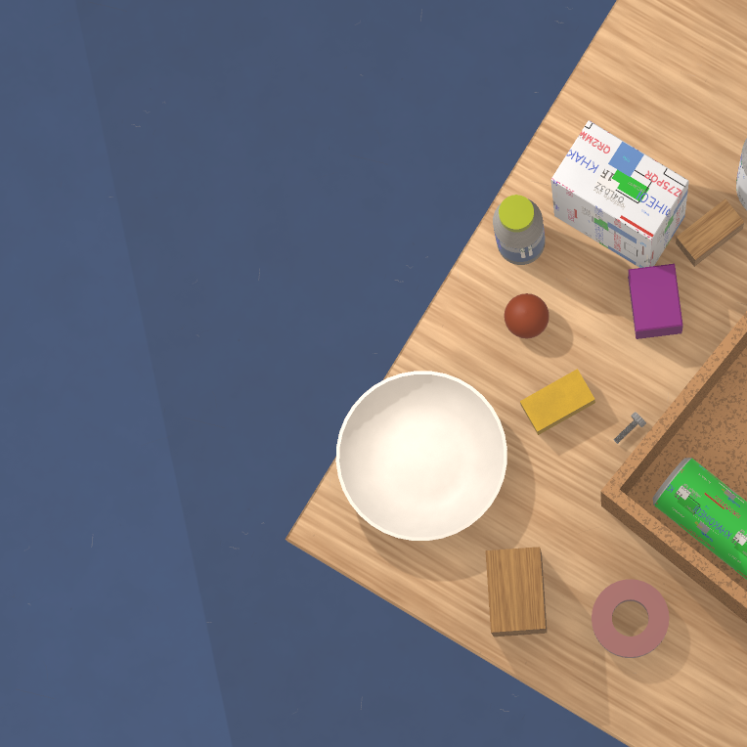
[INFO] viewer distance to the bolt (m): 2.58
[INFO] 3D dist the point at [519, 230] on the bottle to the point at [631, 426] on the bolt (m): 0.21
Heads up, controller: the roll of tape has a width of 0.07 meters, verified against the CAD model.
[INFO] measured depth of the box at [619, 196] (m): 2.61
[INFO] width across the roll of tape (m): 0.07
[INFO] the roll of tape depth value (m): 2.7
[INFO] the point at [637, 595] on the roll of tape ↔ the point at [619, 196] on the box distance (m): 0.37
